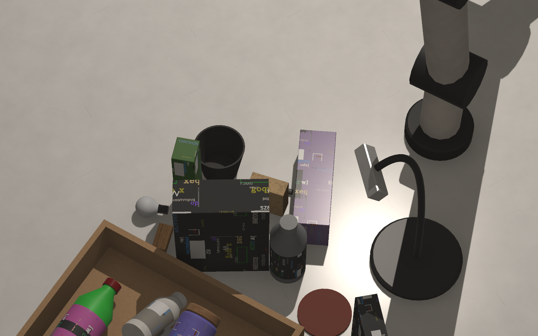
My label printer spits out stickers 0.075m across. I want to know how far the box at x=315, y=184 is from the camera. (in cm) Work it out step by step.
True span ≈ 6.5 cm
Edges: (295, 186), (332, 188)
Span in pixels = √((332 - 295)² + (188 - 186)²) = 37 px
Focal length ≈ 1630 px
Depth = focal length × true span / span in pixels = 1630 × 6.5 / 37 = 286.4 cm
